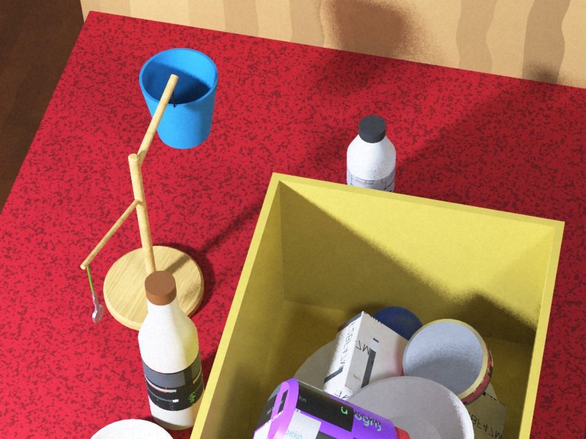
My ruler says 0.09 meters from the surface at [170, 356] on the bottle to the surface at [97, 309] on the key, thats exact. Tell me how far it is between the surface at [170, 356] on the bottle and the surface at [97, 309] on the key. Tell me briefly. 0.09 meters, going by the figure you gave.
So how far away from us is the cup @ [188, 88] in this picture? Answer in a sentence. The depth is 1.34 meters.
